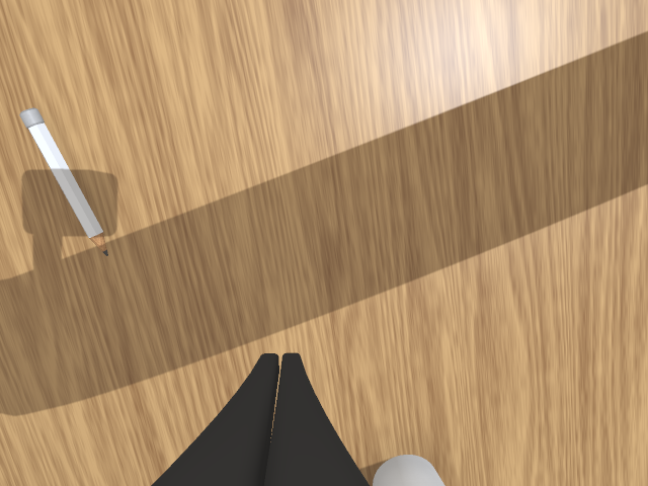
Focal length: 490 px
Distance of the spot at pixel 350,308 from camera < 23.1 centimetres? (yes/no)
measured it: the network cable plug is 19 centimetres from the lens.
No

